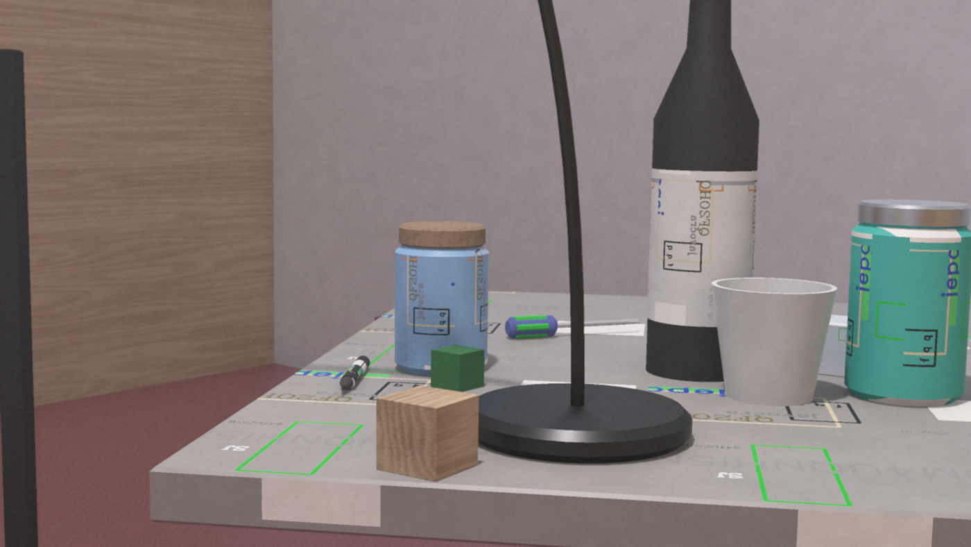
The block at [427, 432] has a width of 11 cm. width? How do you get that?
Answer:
Actual size ≈ 11.0 cm (given)
No estimate is needed, so the answer is 11.0 cm.
